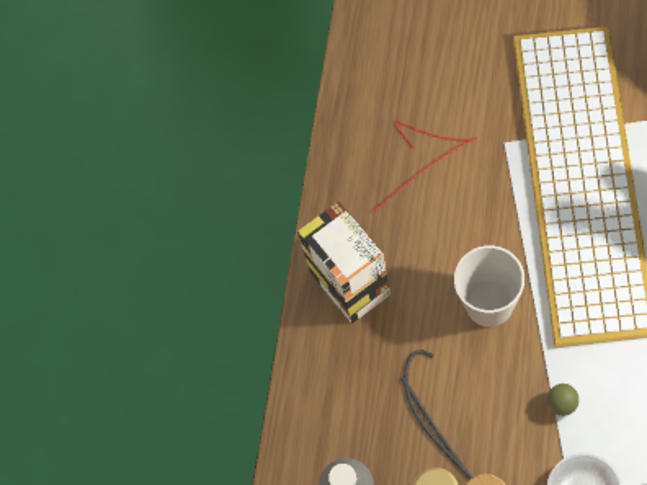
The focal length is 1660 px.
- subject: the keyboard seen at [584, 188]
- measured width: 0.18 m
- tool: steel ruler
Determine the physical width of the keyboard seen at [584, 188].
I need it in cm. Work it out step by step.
Physical span = 18.0 cm (given)
So the width is 18.0 cm.
